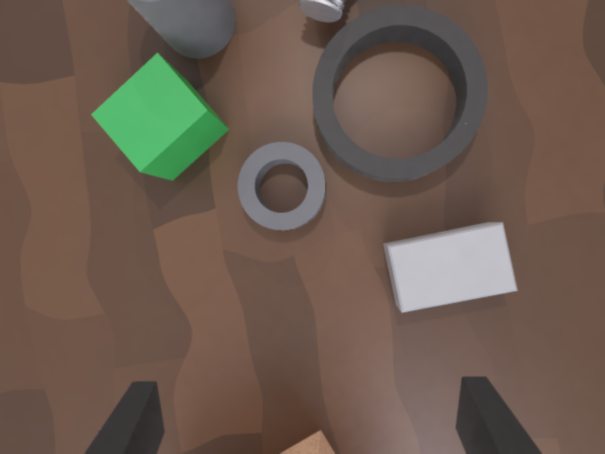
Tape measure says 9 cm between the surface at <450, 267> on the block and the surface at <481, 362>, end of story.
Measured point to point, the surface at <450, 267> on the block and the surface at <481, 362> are 9 cm apart.
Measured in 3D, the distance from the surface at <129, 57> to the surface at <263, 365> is 27.3 cm.
